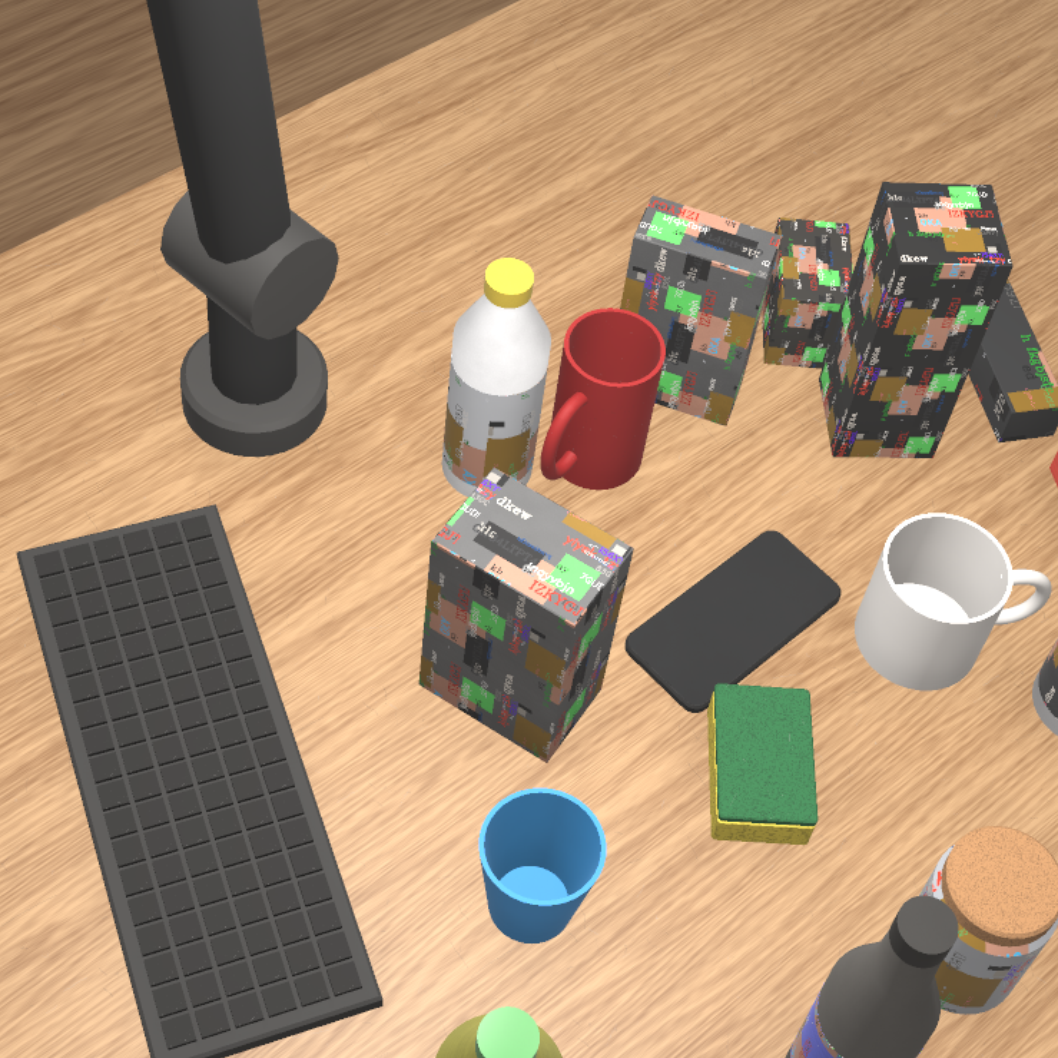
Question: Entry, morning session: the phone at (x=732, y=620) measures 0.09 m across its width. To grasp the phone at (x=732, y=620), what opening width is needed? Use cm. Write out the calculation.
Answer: True span = 9.0 cm (given)
So the width is 9.0 cm.
